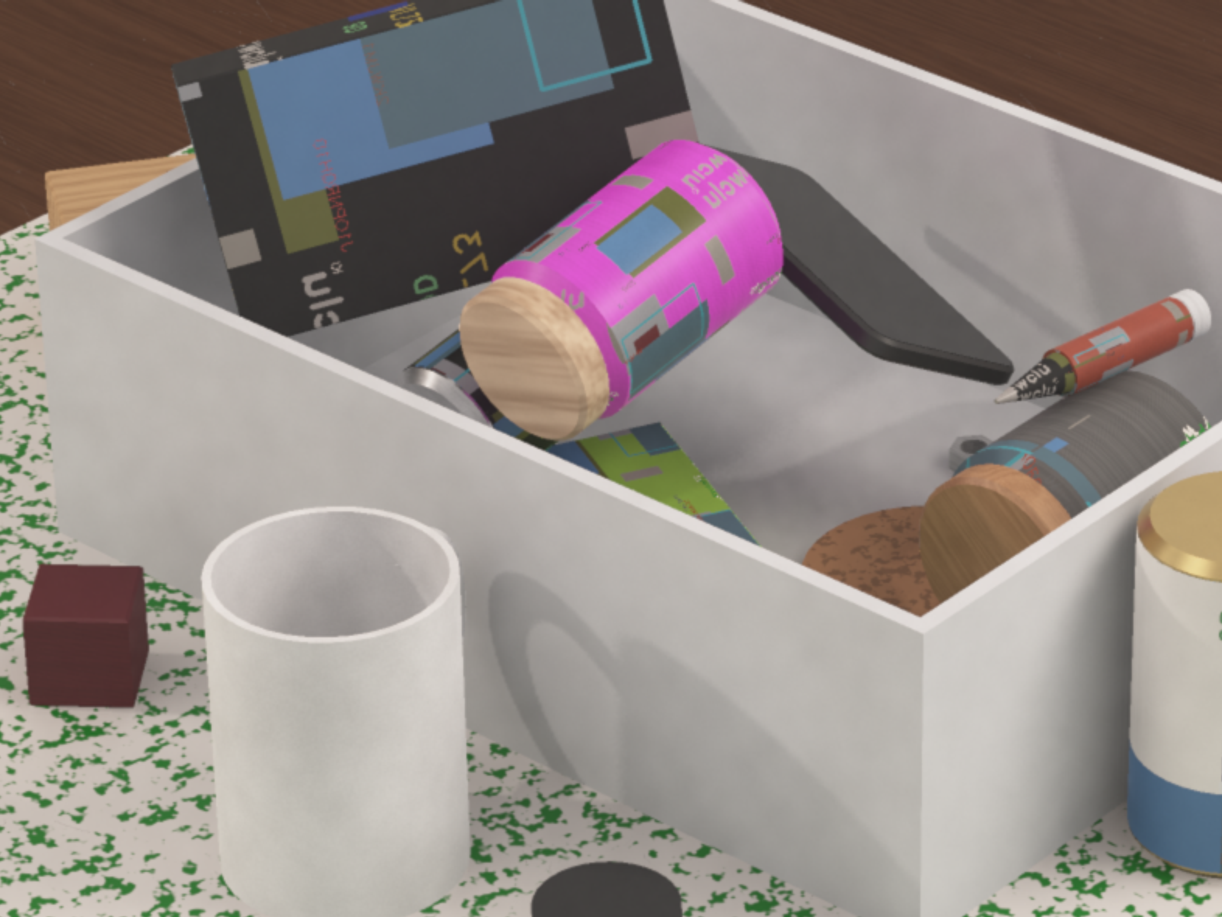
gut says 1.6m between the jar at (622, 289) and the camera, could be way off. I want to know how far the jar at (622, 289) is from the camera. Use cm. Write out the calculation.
Real size ≈ 6.2 cm
Opposite edges: (566, 218), (678, 363)
Apparent size = √((678 − 566)² + (363 − 218)²) = 183 px
Focal length ≈ 5850 px
Distance = focal length × real size ÷ apparent size = 5850 × 6.2 ÷ 183 = 198.2 cm
